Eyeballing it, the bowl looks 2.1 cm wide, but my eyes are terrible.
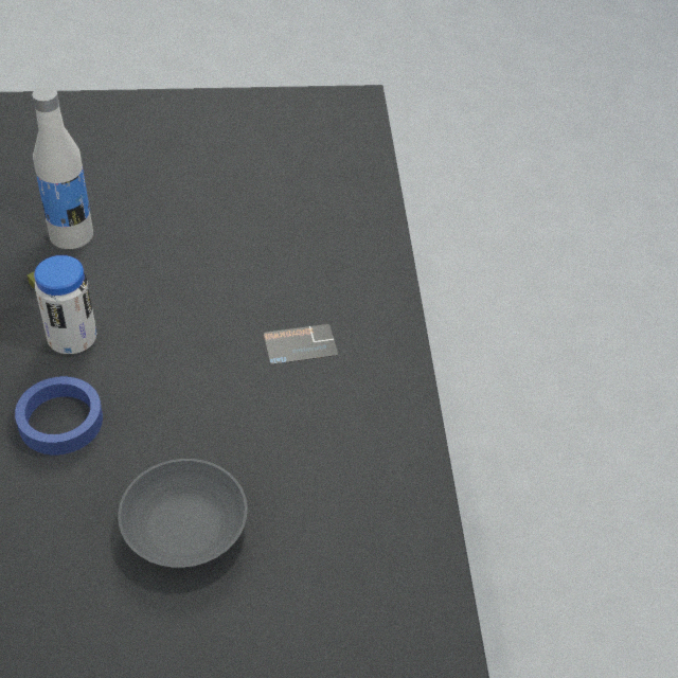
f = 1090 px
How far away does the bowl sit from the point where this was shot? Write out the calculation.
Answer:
Real size ≈ 13.7 cm
Edge pixels: (119, 513), (246, 513)
Size in the image = 246 - 119 = 127 px
Depth = focal length × real size / size in the image = 1090 × 13.7 / 127 = 117.6 cm
